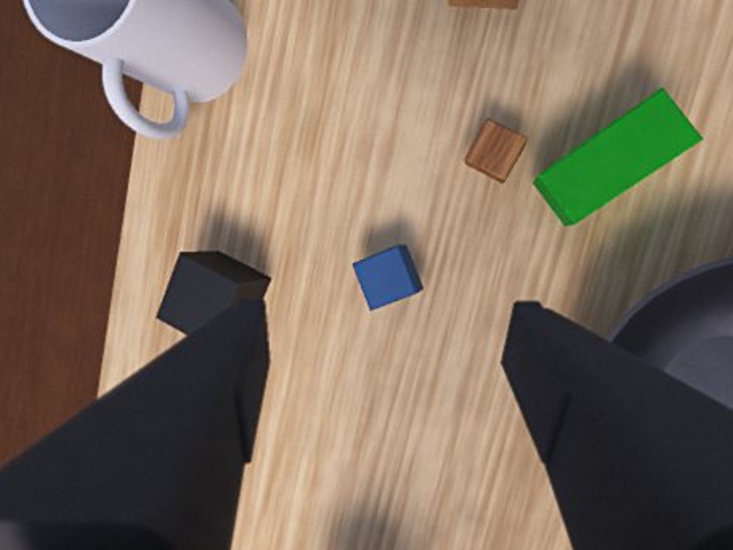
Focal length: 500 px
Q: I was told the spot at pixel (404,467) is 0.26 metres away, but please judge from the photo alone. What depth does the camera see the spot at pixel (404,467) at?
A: ~0.345 metres.
